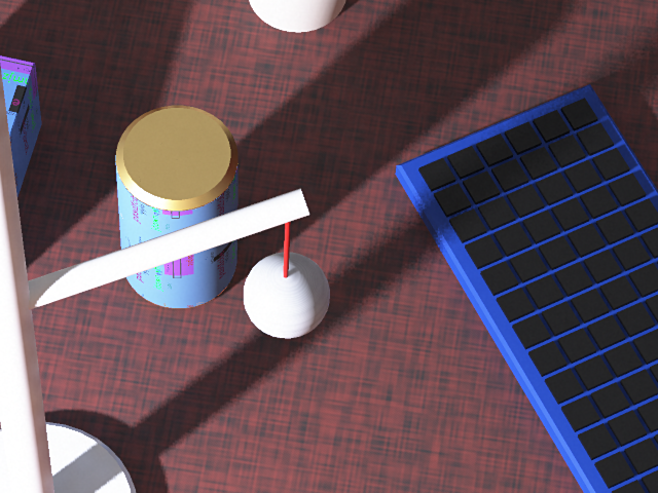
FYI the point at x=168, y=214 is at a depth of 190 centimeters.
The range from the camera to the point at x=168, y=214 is 190 centimeters.
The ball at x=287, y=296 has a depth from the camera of 173 centimeters.
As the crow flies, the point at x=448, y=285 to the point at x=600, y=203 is 13 centimeters.
